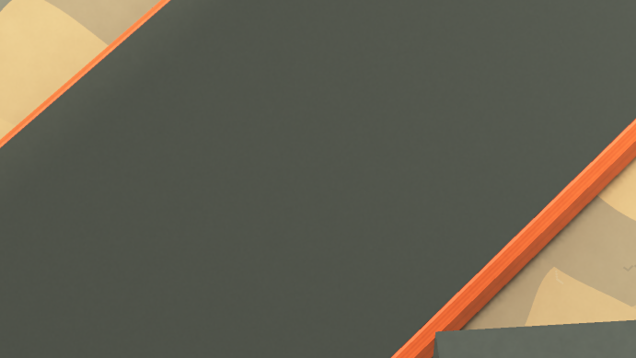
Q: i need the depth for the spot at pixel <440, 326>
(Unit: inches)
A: 22.4
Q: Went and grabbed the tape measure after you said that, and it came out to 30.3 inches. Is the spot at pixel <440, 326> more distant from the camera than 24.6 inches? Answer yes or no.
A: yes
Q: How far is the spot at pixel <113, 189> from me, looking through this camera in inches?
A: 30.9
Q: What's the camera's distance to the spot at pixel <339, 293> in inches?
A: 30.4
